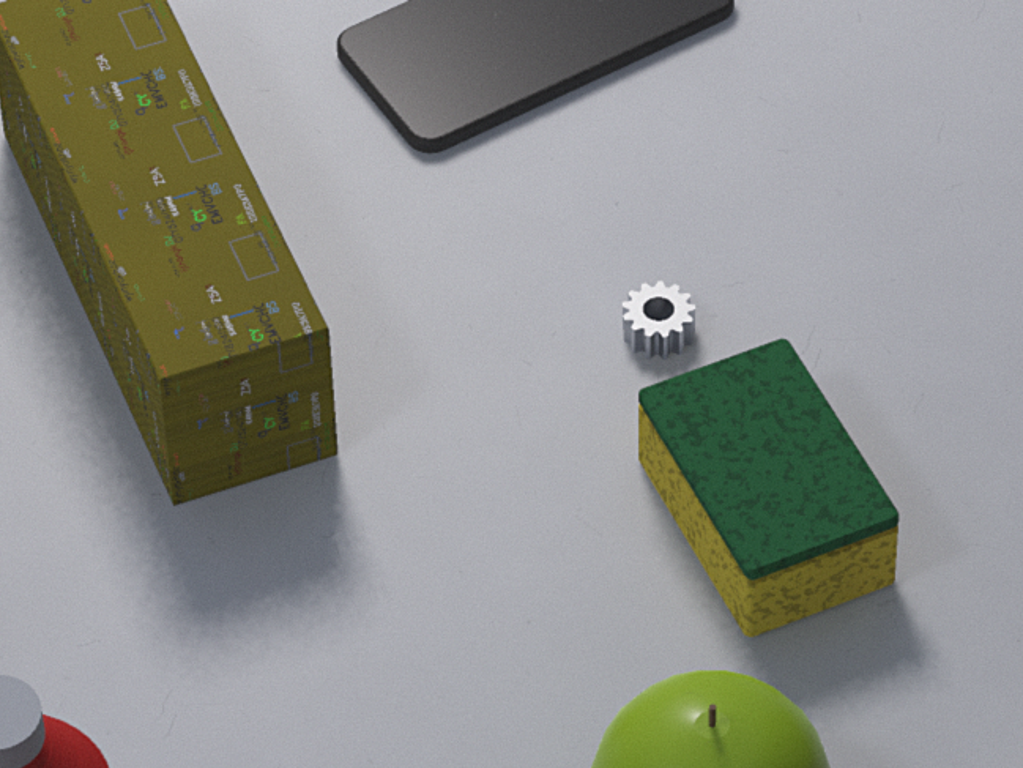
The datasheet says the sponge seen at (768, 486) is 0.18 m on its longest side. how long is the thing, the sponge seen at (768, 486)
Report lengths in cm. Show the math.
True span ≈ 18.0 cm (from the question)
Answer: 18.0 cm
